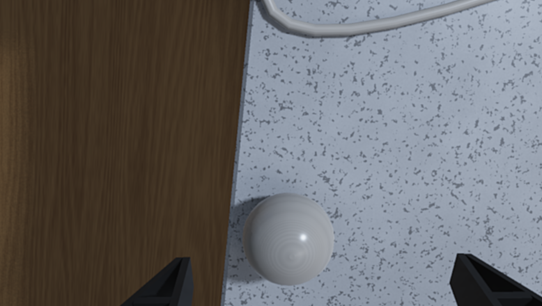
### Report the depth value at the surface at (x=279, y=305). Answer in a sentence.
Relative to the camera, the surface at (x=279, y=305) sits at a depth of 0.248 m.

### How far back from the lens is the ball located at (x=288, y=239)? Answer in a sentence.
The ball located at (x=288, y=239) sits 0.197 m from the camera.

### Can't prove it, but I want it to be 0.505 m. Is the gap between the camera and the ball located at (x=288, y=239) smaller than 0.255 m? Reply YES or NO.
YES.

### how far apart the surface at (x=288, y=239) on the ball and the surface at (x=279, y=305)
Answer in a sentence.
The surface at (x=288, y=239) on the ball and the surface at (x=279, y=305) are 0.067 m apart.

